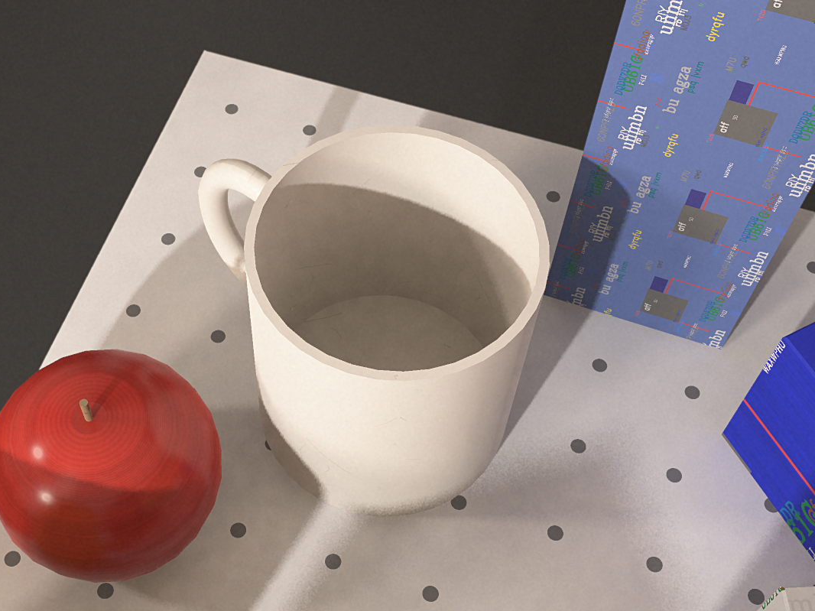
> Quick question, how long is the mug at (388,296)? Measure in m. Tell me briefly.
The span of the mug at (388,296) along its longest direction is 0.133 metres.
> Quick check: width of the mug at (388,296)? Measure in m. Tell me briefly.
The true width of the mug at (388,296) is 0.094 metres.
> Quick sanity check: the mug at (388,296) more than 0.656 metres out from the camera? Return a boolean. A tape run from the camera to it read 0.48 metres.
False
